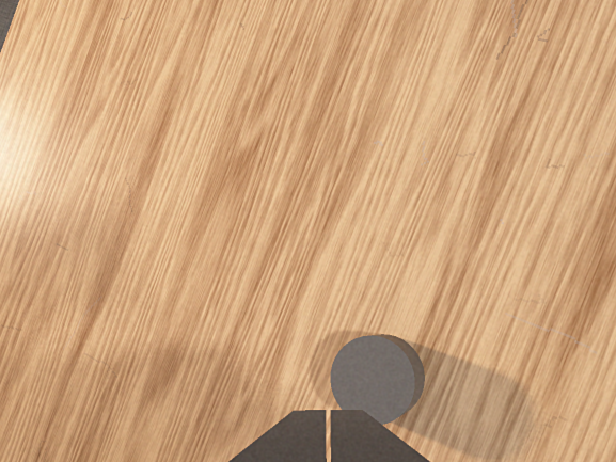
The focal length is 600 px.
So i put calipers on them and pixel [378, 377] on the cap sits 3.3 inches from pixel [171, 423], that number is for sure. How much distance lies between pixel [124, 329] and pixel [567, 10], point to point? ~7.2 inches
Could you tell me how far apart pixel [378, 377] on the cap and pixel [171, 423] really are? 3.3 inches
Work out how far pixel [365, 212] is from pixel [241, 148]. ~2.1 inches
